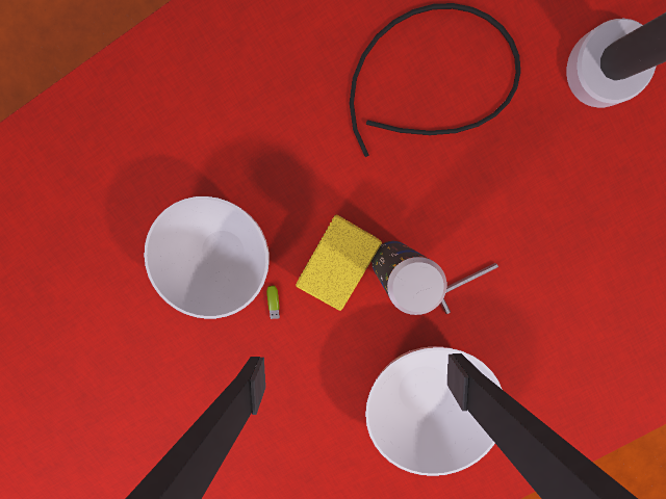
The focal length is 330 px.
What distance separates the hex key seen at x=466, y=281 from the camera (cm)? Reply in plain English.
The distance from the camera to the hex key seen at x=466, y=281 is 42 cm.
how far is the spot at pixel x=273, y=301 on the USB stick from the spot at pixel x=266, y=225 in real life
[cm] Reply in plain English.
The straight-line distance between the spot at pixel x=273, y=301 on the USB stick and the spot at pixel x=266, y=225 is 10 cm.
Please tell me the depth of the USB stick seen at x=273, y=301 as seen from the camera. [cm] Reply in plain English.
Relative to the camera, the USB stick seen at x=273, y=301 sits at a depth of 42 cm.
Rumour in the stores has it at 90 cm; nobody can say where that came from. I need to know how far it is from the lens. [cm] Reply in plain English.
Measured from the camera, the USB stick seen at x=273, y=301 is 42 cm away.
